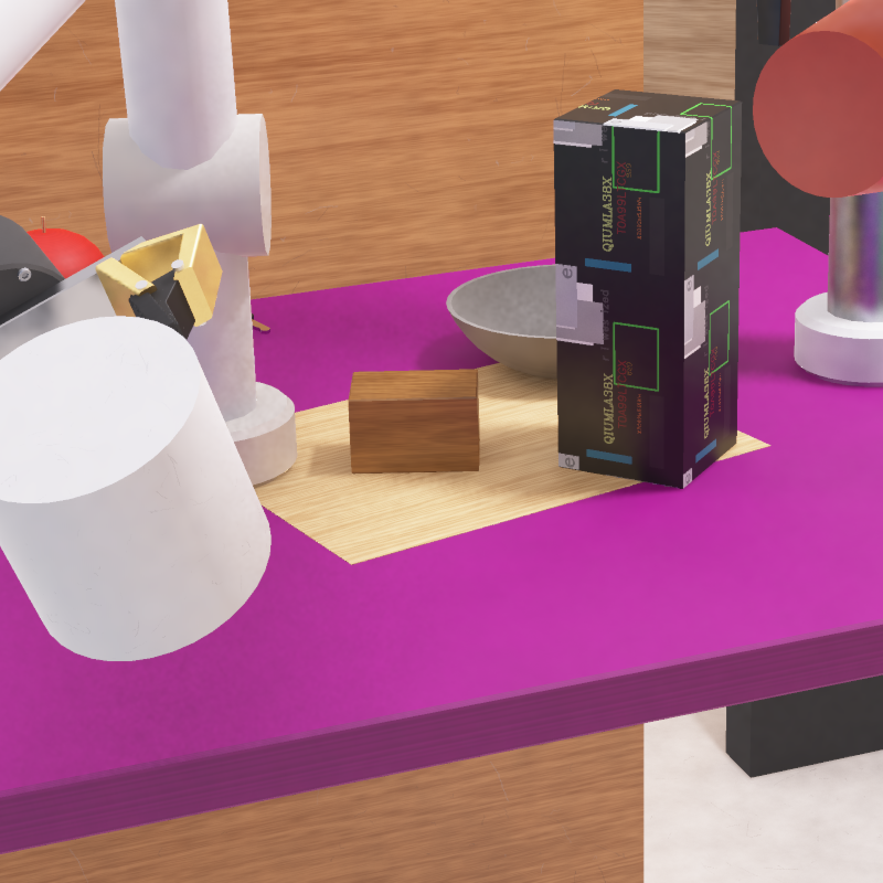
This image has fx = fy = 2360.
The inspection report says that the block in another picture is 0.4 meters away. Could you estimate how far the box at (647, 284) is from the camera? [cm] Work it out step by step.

True size ≈ 10.0 cm
Edge pixels: (556, 289), (738, 289)
Size in the image = 738 - 556 = 182 px
Distance = focal length · true size / size in the image = 2360 · 10.0 / 182 = 129.7 cm
